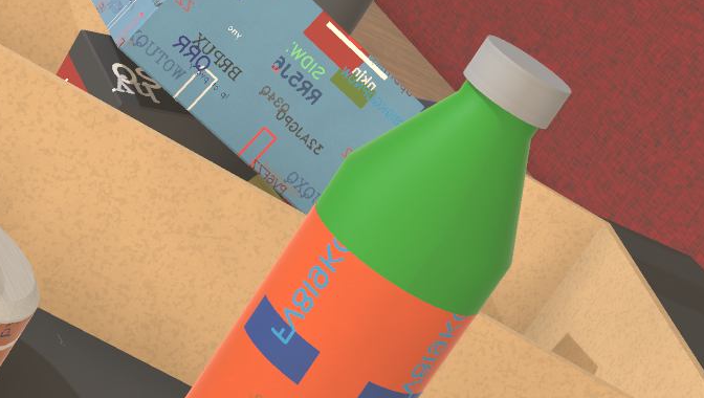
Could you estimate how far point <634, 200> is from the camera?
434.7 centimetres.
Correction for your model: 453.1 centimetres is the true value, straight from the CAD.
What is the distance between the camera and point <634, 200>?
453.1 centimetres.
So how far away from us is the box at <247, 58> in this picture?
76.5 centimetres.
